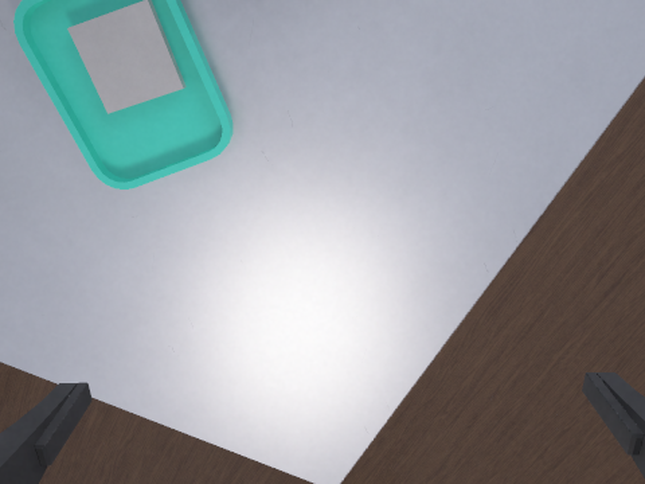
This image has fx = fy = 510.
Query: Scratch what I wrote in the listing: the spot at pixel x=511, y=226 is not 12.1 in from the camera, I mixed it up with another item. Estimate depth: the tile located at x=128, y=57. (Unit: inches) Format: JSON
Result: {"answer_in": 12.2}
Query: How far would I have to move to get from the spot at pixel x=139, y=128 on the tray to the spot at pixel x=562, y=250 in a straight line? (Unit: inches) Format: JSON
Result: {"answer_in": 50.9}
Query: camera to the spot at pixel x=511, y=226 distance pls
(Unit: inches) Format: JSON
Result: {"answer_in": 14.2}
